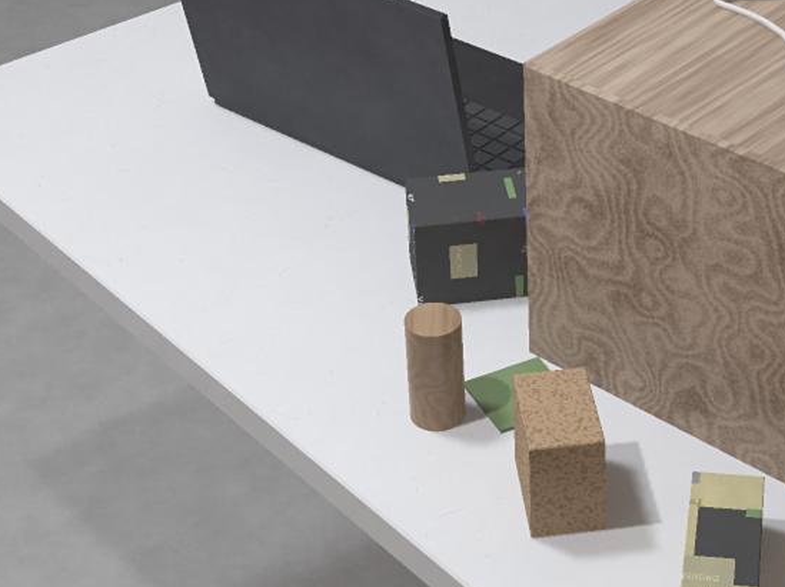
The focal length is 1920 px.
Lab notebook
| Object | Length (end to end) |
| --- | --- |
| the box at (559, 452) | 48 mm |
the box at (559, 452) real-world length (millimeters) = 48
